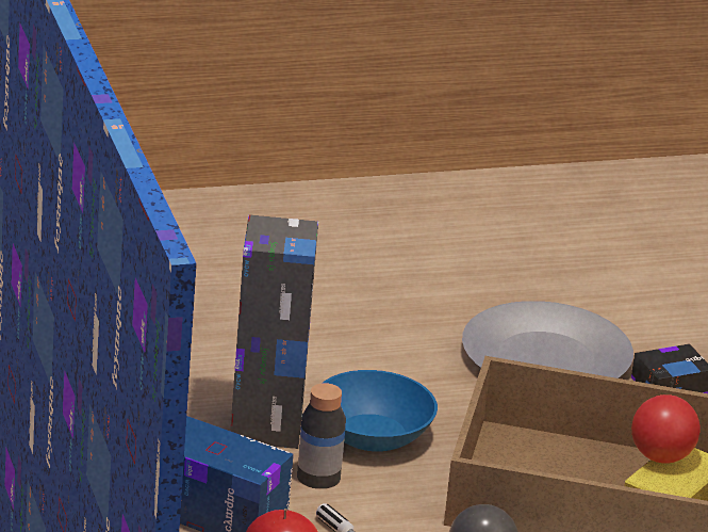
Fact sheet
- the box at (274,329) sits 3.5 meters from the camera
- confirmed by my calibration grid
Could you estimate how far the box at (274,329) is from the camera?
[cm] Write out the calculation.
Distance from the camera = 350.0 cm (given)
So the depth is 350.0 cm.
